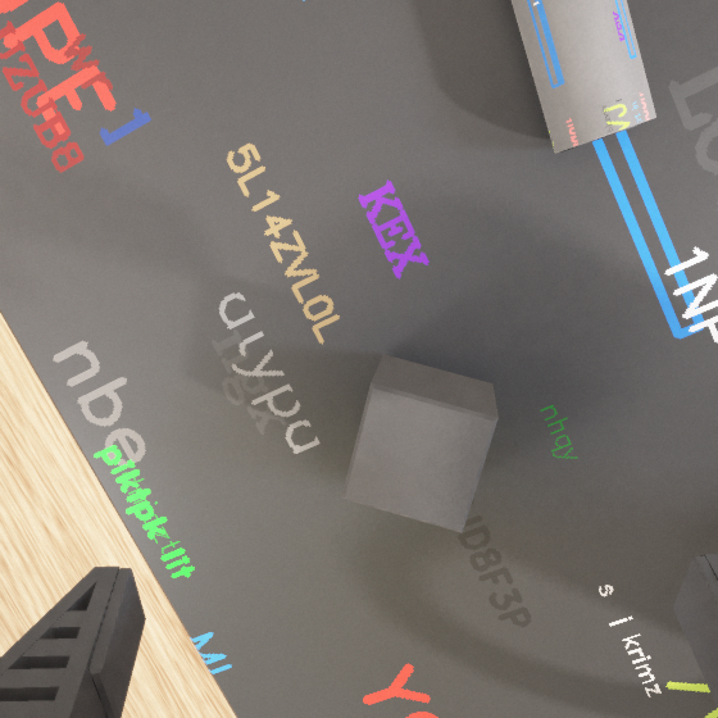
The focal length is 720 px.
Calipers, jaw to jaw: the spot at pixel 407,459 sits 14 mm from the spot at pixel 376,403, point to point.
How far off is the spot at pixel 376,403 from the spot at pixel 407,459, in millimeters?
From the spot at pixel 407,459 to the spot at pixel 376,403 it is 14 mm.
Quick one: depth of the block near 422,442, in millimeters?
Along the camera's viewing axis, the block near 422,442 is 152 mm out.
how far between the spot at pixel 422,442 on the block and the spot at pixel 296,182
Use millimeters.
Taking depth into account, the spot at pixel 422,442 on the block and the spot at pixel 296,182 are 68 mm apart.
